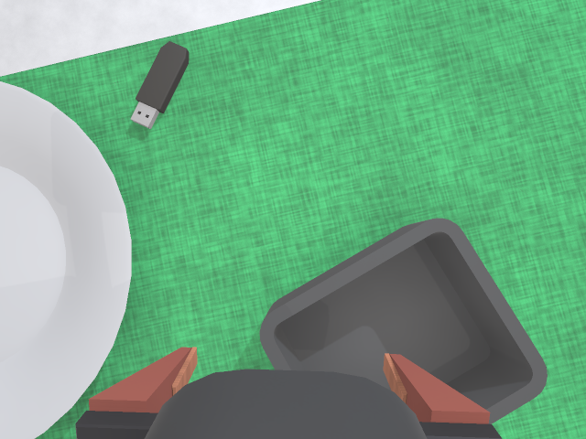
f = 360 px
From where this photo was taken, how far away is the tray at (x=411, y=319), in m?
0.206 m.
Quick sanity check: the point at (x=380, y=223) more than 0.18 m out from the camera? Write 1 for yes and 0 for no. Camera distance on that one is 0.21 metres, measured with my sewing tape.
1.
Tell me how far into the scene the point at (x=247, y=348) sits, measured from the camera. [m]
0.205 m.
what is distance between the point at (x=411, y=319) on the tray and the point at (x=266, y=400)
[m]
0.147 m.
